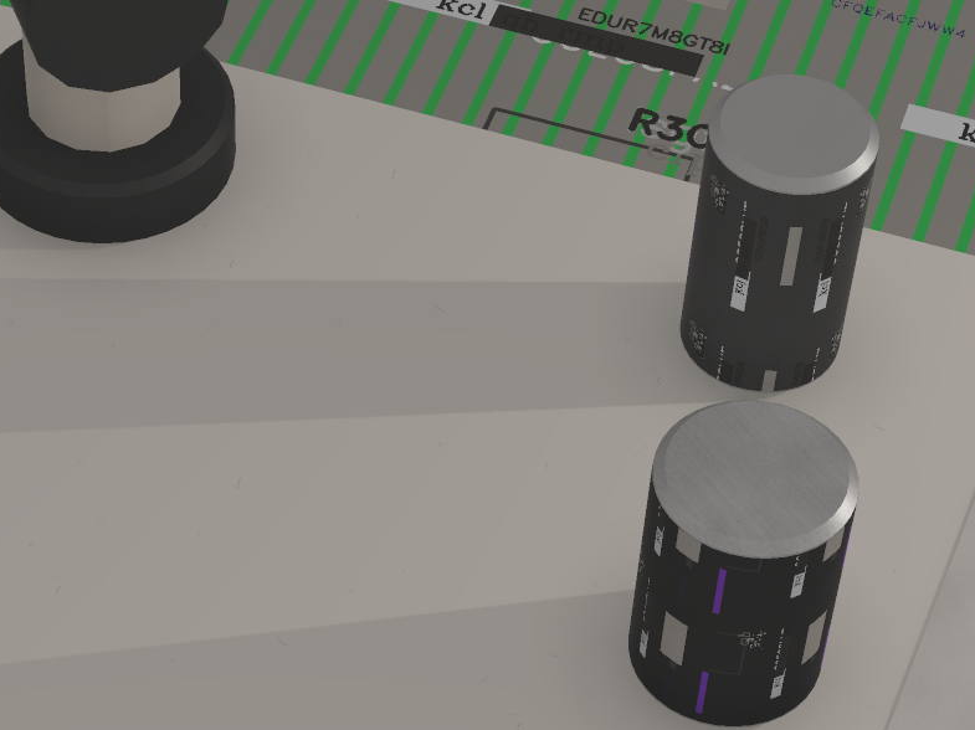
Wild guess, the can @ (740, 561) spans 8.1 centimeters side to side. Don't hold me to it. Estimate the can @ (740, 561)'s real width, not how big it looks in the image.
7.2 centimeters, roughly.
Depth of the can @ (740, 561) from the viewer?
Roughly 115.3 centimeters from the viewpoint.
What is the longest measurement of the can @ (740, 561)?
That's around 12.6 centimeters.
